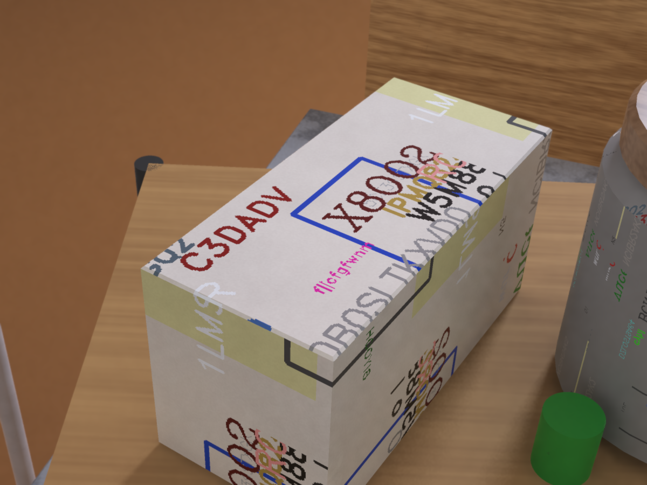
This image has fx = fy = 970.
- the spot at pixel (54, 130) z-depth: 228.3 cm
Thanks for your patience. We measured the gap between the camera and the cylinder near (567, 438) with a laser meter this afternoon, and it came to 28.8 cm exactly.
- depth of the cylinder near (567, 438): 28.8 cm
